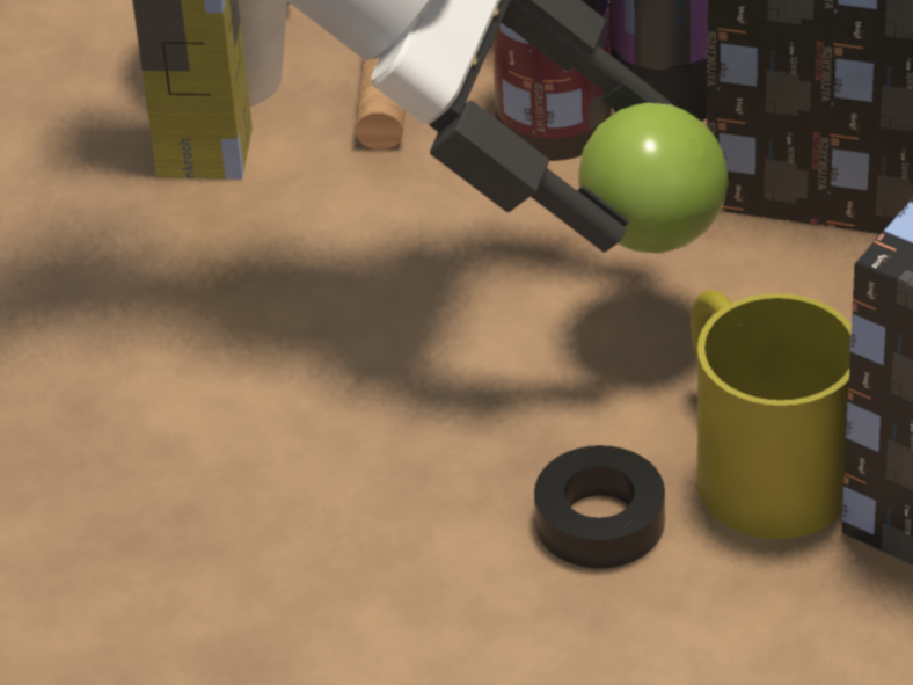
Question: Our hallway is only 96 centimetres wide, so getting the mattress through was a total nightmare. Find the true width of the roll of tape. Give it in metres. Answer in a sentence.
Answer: The width of the roll of tape is 0.06m.

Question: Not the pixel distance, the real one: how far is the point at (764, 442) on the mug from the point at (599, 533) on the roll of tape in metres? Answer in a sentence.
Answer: The direct distance between the point at (764, 442) on the mug and the point at (599, 533) on the roll of tape works out to 0.09m.

